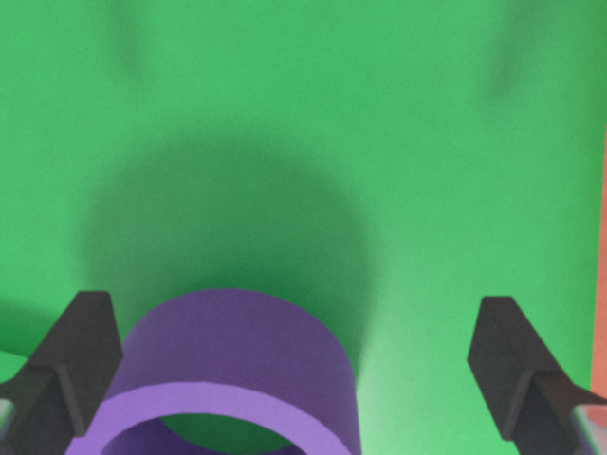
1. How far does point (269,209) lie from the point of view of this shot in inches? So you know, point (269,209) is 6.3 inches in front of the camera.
6.3
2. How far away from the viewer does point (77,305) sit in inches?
4.3
